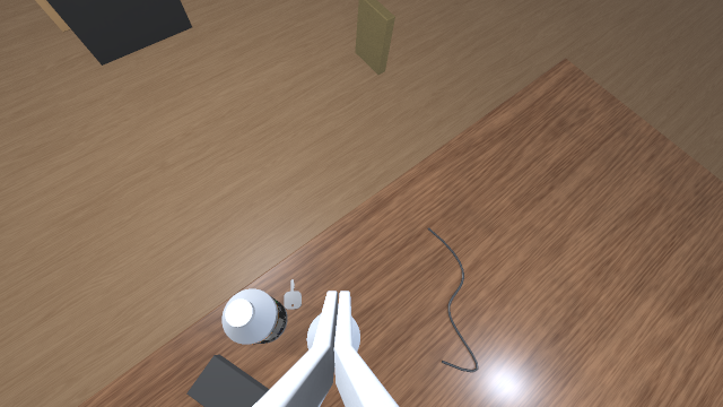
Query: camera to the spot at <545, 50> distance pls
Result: ~76 inches
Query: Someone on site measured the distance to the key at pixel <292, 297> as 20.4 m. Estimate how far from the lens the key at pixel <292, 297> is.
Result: About 20.4 inches, going by the photo. Is 20.4 m a typo?
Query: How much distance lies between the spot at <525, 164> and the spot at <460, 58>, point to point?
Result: ~56.3 inches
